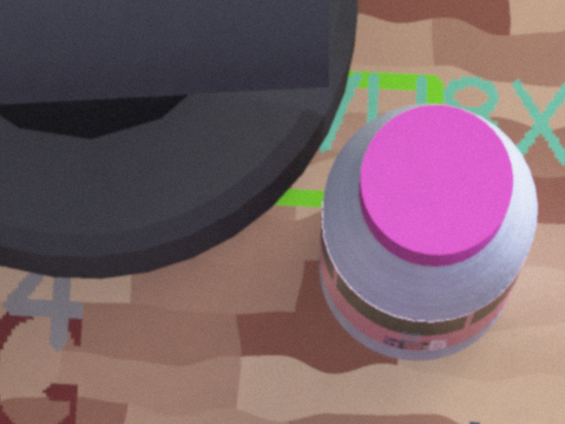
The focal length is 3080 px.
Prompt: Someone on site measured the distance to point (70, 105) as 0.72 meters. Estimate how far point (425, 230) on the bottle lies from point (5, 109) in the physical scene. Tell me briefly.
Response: Straight line: 0.117 meters.

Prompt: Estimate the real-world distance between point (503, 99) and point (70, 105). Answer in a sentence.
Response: It comes to 0.131 meters.

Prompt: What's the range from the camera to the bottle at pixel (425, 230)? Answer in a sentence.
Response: It's 0.683 meters away.

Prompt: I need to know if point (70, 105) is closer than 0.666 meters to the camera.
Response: no

